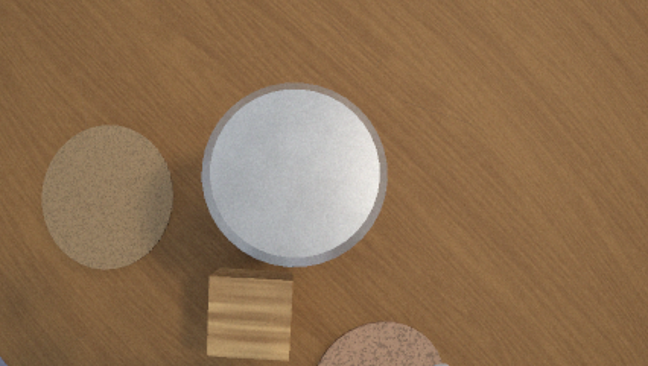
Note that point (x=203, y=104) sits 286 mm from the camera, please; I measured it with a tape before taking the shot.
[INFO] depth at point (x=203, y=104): 286 mm.
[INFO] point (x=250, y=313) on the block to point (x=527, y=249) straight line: 190 mm.
